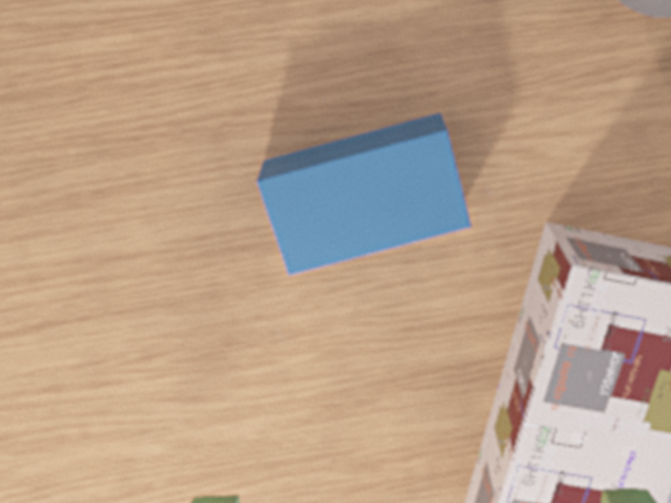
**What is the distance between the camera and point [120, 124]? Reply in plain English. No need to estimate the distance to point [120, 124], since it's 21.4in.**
The depth is 21.4in.

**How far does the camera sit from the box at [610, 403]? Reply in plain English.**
The camera is 20.3in from the box at [610, 403].

